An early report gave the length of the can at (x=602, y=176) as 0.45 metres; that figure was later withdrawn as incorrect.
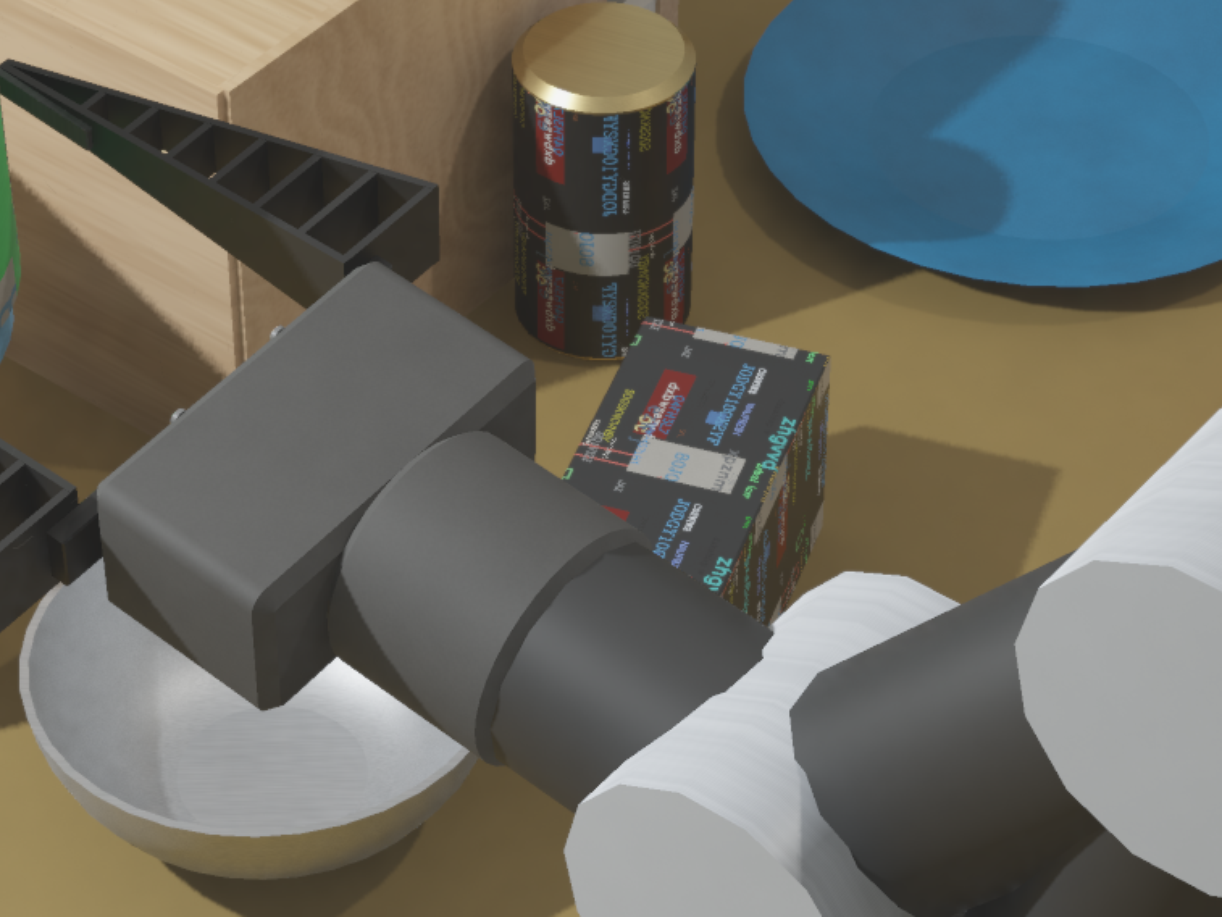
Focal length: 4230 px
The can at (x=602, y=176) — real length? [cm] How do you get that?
Depth: about 154.6 cm
Edge pixels: (603, 2), (603, 360)
Apparent size = 360 - 2 = 358 px
Physical size = depth * apparent size / focal length = 154.6 * 358 / 4230 = 13.1 cm
